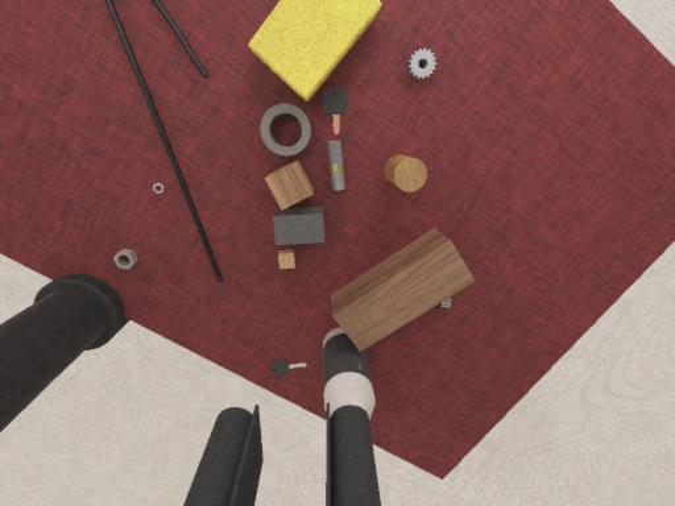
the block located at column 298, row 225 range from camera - 37 centimeters
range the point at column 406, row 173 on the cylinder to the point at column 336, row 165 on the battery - 7 centimeters
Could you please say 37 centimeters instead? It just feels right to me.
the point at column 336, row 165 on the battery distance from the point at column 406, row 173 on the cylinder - 7 centimeters
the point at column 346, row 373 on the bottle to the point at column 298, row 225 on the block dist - 16 centimeters
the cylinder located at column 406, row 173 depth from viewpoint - 35 centimeters
